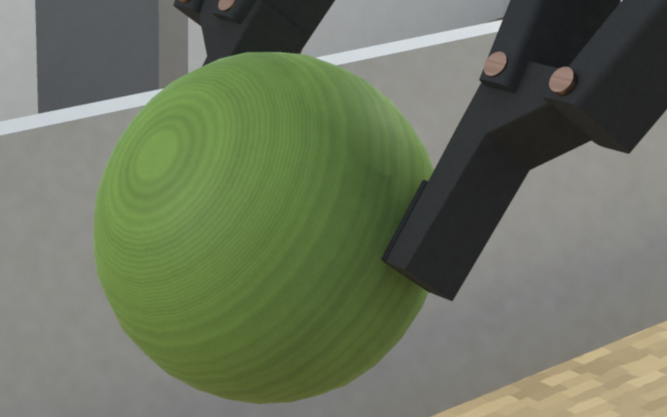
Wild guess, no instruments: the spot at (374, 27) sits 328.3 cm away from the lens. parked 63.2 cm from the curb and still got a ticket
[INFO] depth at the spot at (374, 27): 429.3 cm
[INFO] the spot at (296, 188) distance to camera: 28.4 cm
